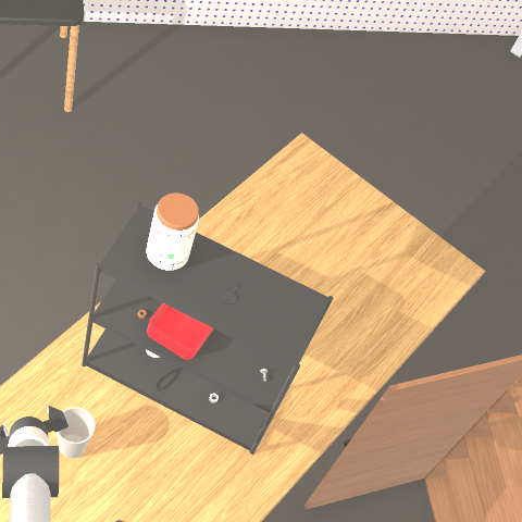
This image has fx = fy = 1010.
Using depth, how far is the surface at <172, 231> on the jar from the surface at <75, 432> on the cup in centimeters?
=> 59cm
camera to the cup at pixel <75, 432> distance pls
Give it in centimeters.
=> 225cm
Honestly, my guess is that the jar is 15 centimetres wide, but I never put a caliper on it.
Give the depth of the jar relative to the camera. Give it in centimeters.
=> 191cm
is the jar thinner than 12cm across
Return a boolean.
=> true
